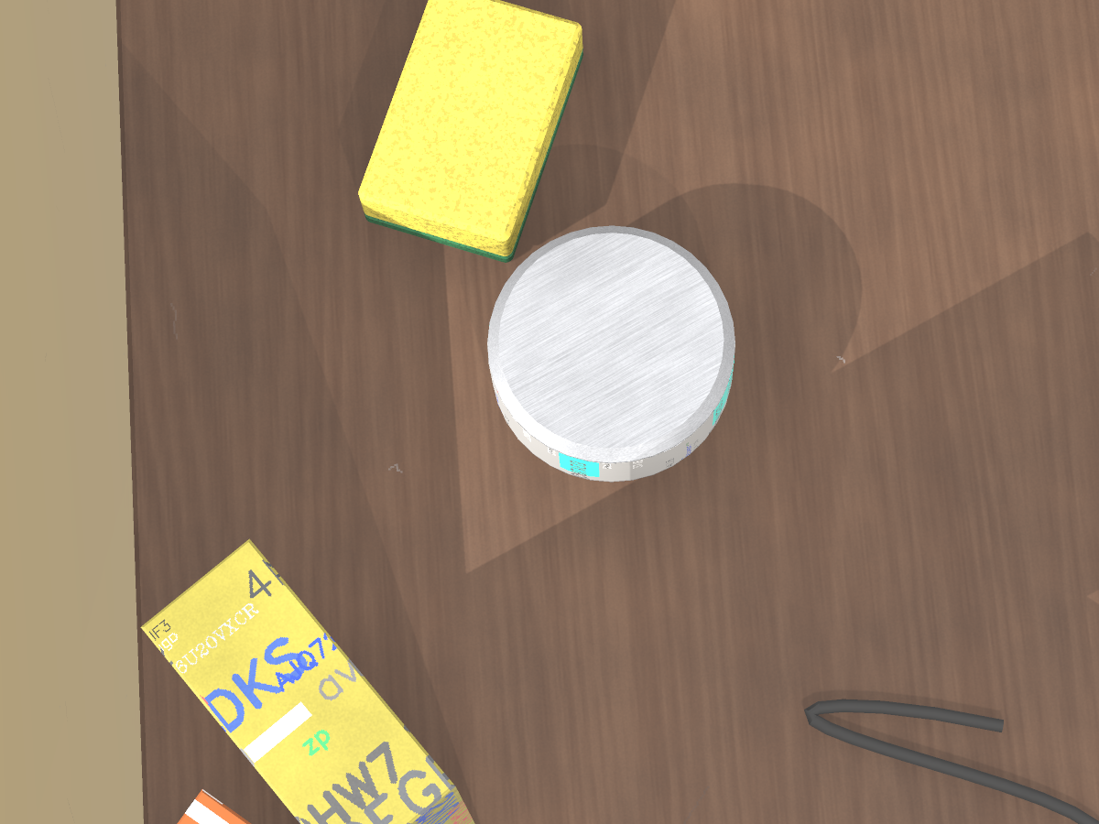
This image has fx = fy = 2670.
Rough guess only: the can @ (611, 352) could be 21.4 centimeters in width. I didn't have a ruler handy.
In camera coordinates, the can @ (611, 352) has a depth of 91 centimeters.
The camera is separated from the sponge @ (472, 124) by 94.3 centimeters.
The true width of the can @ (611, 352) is 8.4 centimeters.
